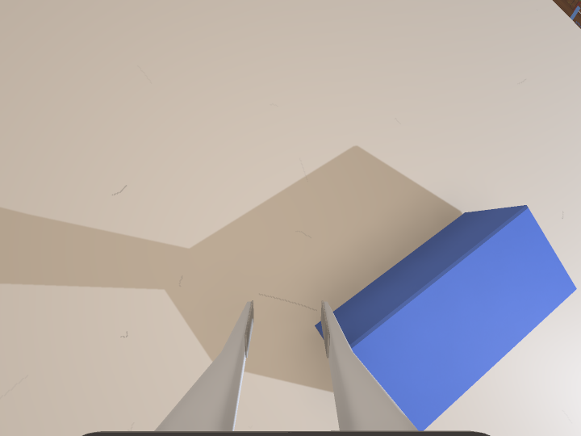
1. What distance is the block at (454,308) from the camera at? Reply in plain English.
About 16.7 cm.
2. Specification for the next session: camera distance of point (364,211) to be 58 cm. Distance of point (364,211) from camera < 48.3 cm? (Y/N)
Y
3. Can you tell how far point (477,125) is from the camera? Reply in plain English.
24.2 cm or so.
